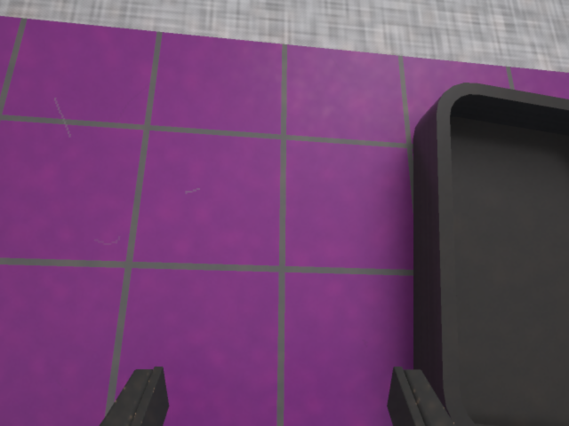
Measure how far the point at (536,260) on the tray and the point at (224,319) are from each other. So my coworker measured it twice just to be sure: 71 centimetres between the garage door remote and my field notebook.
12.1 centimetres
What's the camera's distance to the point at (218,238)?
13.2 centimetres
